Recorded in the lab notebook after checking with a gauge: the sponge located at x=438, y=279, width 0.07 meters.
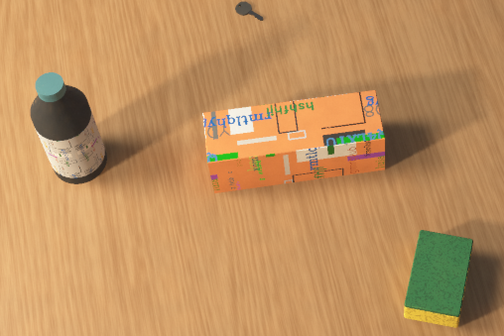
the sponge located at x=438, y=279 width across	0.07 meters.
